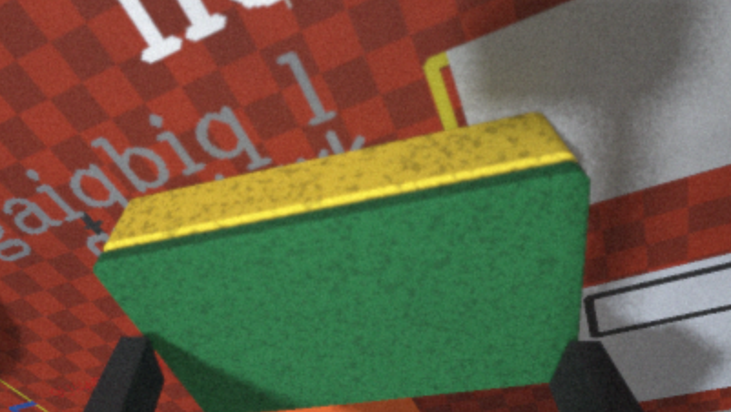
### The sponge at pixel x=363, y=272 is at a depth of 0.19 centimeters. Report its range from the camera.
I think there's been a mix-up: it looks like 11.2 centimeters, not 0.19 centimeters.

